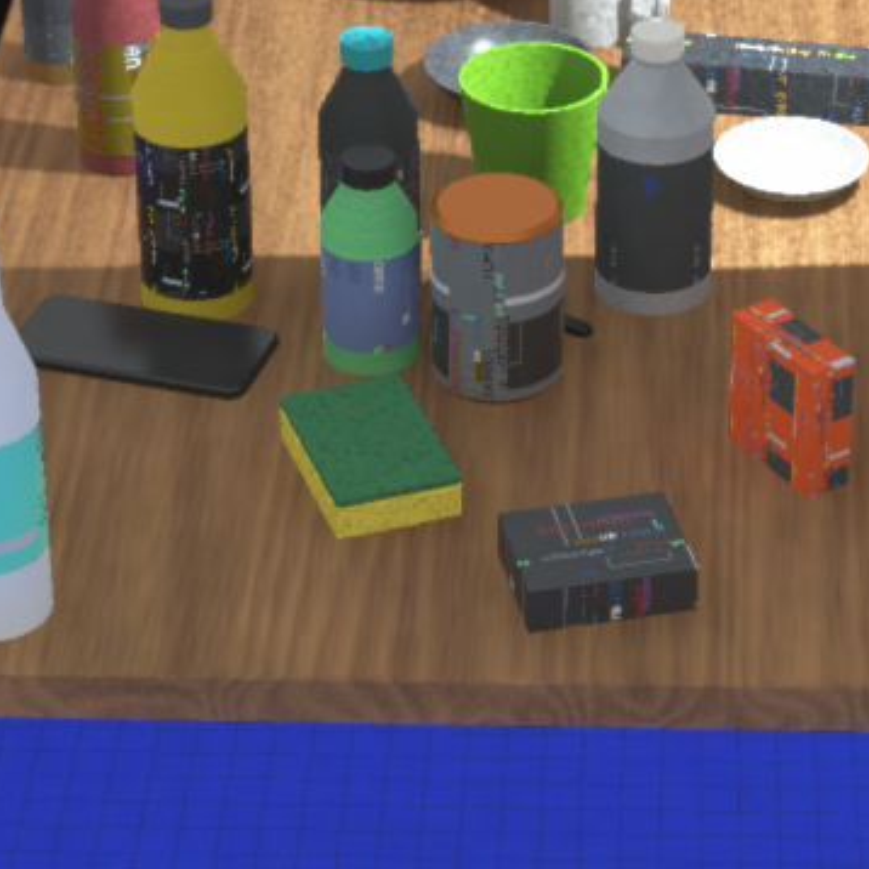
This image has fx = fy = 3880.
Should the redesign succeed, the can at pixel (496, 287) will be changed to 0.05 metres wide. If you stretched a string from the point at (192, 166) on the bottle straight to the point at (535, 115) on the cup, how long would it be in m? 0.21 metres
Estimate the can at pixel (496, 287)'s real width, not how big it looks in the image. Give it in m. 0.07 metres
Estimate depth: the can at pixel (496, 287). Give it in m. 2.12 metres
